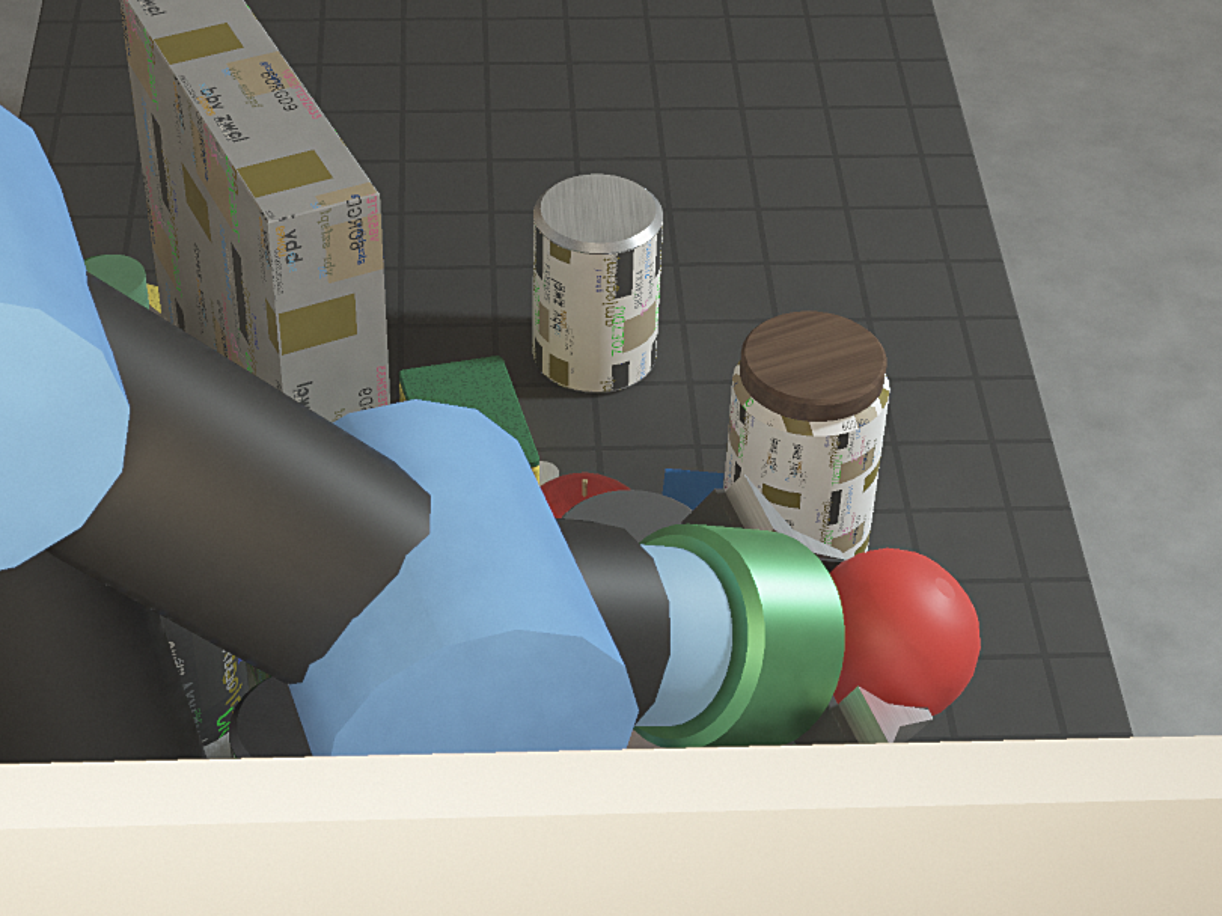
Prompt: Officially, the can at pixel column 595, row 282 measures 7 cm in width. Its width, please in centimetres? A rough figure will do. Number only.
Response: 7

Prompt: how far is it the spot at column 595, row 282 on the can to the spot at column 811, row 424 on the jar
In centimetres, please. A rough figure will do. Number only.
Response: 20

